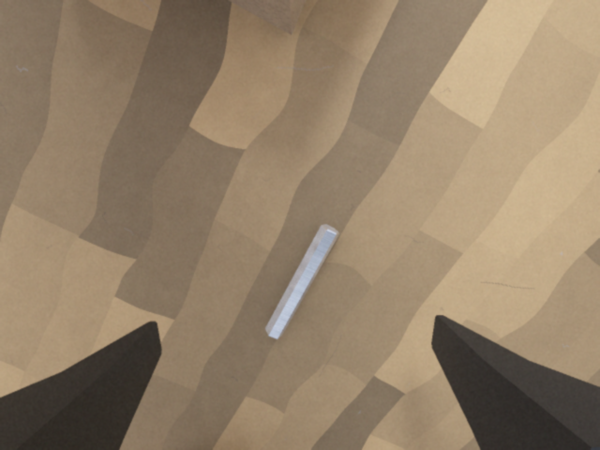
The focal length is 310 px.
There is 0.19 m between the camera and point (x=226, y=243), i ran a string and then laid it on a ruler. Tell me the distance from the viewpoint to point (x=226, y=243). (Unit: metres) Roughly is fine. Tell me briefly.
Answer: You said it's 0.19 m.
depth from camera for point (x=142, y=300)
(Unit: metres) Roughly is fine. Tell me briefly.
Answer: 0.2 m.
